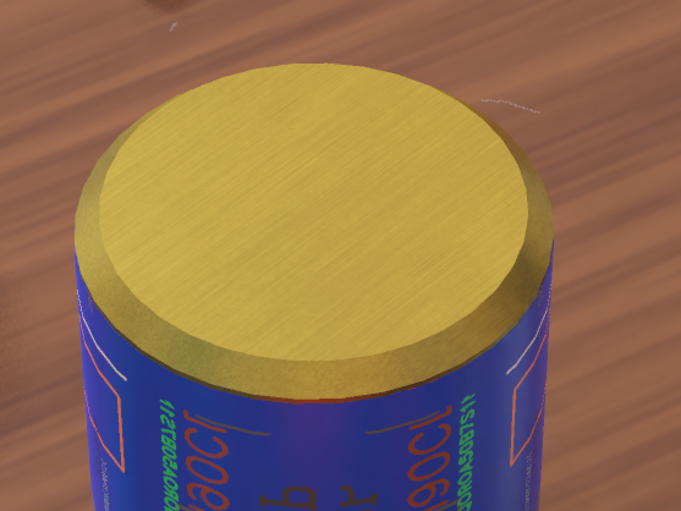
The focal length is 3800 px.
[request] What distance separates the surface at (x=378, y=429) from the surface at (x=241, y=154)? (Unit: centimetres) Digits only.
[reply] 5.3
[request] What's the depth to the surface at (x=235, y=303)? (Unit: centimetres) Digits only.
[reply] 57
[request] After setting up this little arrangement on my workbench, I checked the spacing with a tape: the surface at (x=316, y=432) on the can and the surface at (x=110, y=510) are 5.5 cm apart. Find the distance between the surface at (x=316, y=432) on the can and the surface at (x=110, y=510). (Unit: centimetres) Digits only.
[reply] 5.5
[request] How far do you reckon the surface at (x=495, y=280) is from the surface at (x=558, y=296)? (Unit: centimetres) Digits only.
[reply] 15.2
